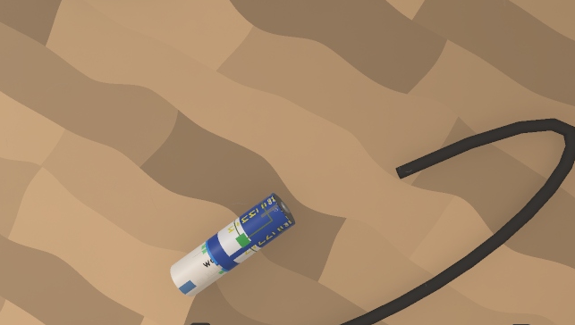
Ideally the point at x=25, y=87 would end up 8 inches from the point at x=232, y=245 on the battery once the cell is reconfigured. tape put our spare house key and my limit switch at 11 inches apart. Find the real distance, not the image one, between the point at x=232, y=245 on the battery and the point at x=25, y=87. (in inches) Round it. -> 6 inches
